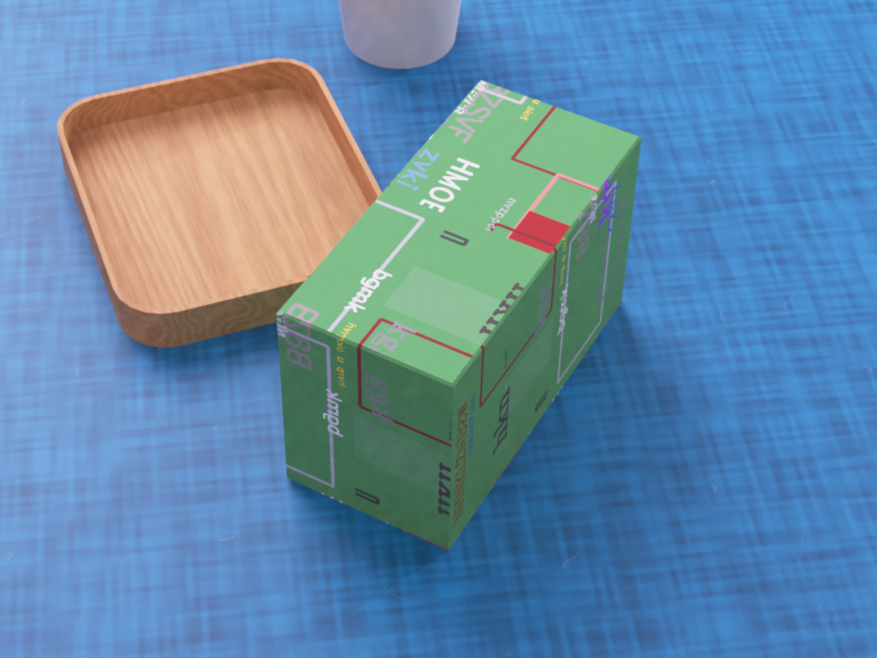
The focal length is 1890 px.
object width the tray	10.6 cm
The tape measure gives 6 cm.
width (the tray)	6 cm
